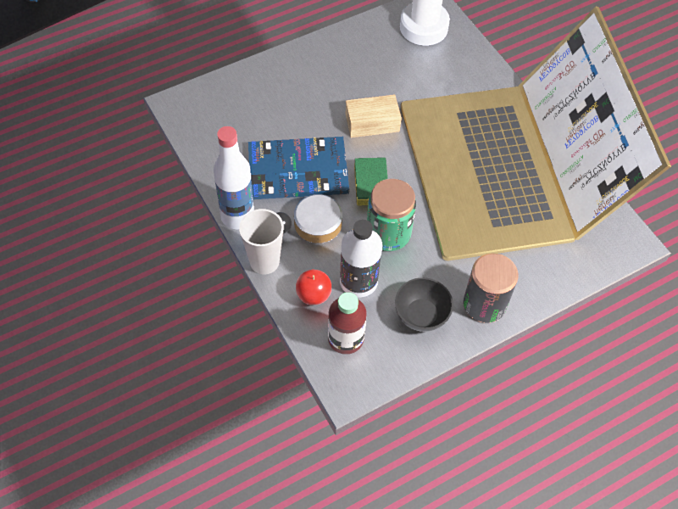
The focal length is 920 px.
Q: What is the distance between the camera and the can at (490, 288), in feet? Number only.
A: 4.8
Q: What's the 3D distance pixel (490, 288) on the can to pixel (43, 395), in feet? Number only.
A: 4.8
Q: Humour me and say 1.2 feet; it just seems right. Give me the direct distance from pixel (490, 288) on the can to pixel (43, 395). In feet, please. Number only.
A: 4.8
